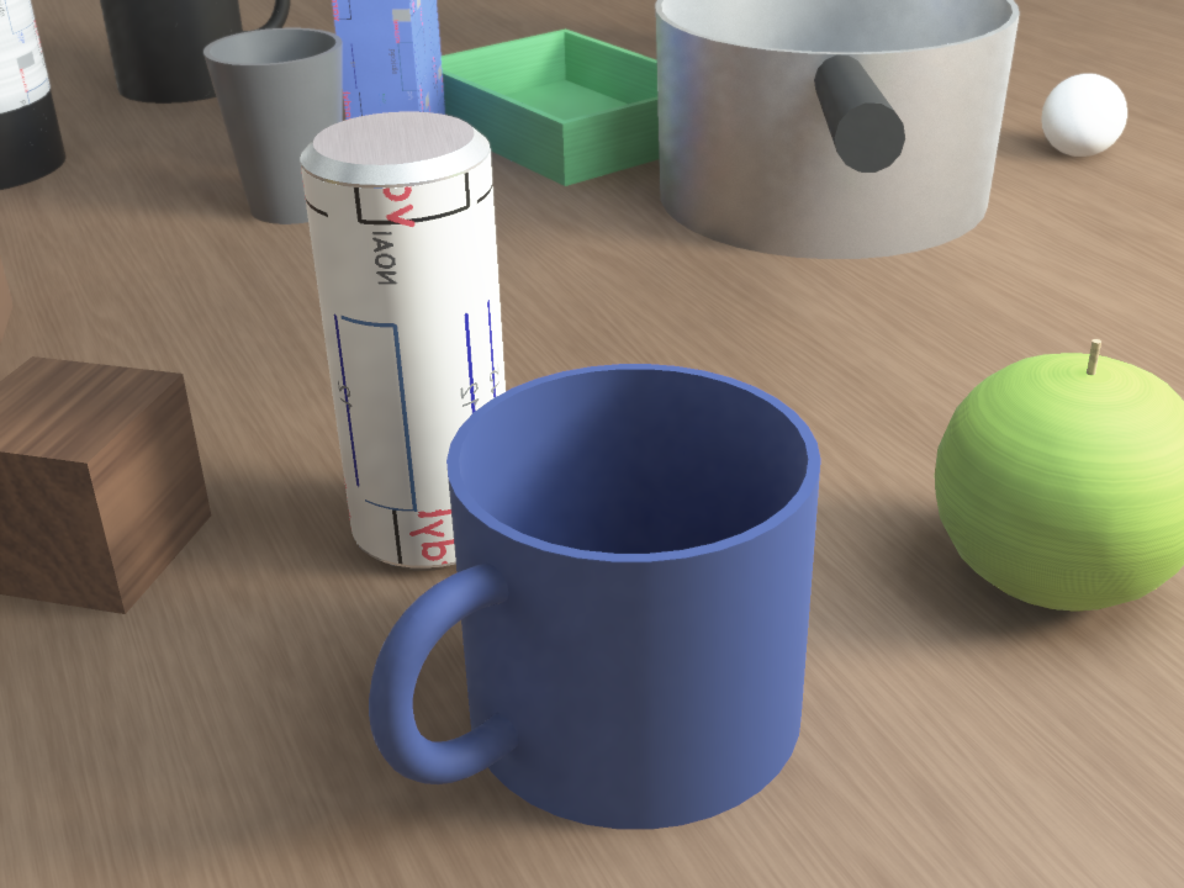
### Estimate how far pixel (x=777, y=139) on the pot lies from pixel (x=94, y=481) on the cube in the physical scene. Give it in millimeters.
343 millimetres

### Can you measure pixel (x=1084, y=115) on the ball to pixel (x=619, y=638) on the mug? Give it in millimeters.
520 millimetres

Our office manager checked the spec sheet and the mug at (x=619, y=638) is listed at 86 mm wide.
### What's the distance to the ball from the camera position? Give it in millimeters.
682 millimetres

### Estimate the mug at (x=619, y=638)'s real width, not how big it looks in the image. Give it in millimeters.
86 millimetres

